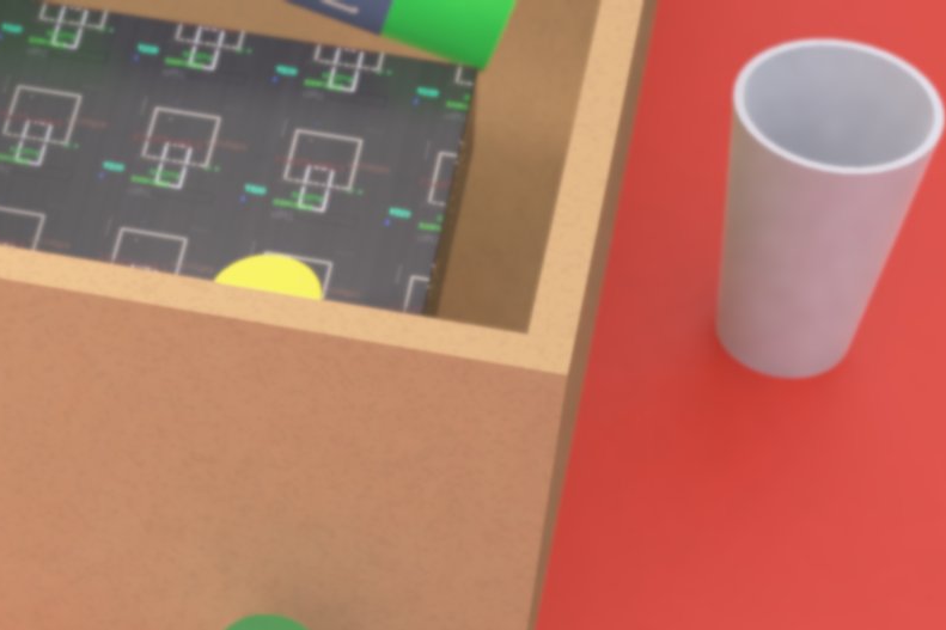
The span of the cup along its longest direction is 124 mm.
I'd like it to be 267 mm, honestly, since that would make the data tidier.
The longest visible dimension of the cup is 124 mm.
